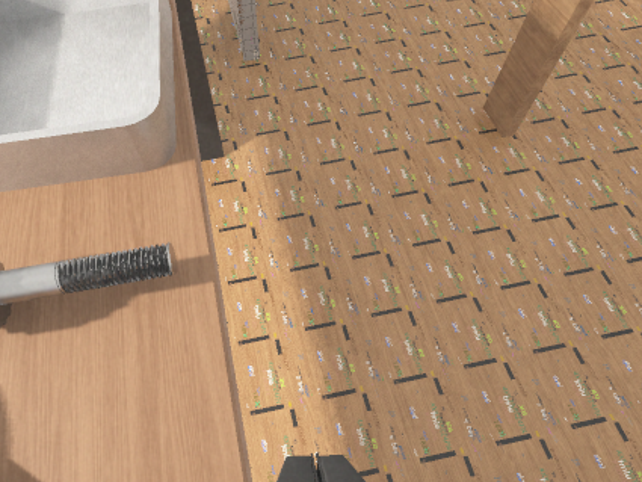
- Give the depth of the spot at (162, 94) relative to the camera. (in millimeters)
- about 292 millimeters
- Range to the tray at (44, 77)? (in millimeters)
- about 349 millimeters
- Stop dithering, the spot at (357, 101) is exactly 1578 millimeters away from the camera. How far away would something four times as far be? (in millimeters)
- 6312 millimeters
